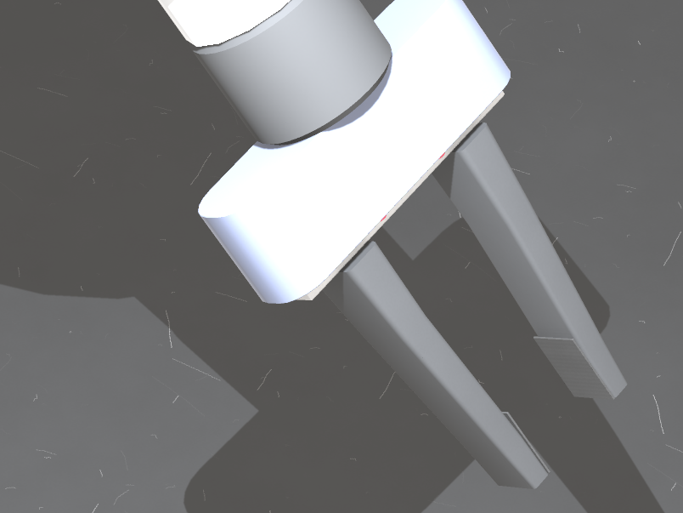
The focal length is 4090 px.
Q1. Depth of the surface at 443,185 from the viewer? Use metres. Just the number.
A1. 1.5

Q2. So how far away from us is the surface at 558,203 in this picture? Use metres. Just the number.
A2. 1.86

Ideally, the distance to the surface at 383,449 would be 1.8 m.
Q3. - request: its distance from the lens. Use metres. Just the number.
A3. 1.75

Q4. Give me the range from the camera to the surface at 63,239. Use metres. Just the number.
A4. 1.83

